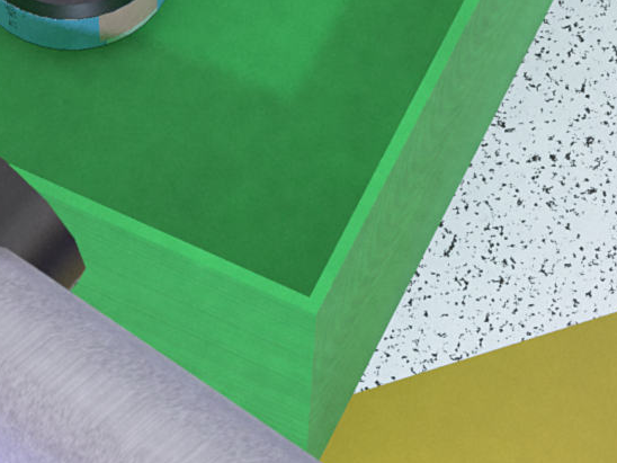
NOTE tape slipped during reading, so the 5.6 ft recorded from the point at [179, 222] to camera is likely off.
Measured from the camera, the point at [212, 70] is 4.8 ft away.
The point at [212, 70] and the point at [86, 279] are 0.6 ft apart.
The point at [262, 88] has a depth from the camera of 4.8 ft.
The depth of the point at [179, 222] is 4.7 ft.
